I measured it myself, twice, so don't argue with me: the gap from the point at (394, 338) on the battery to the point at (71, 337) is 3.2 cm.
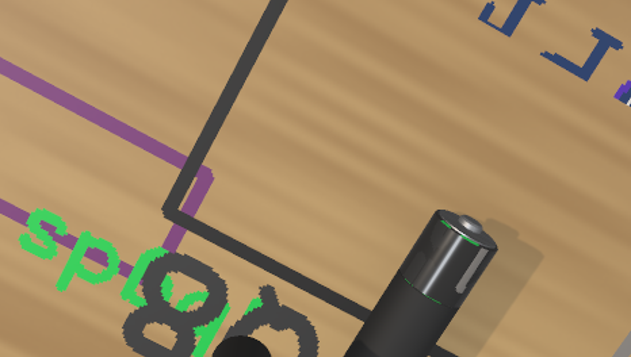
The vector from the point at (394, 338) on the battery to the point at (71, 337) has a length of 3.2 cm.
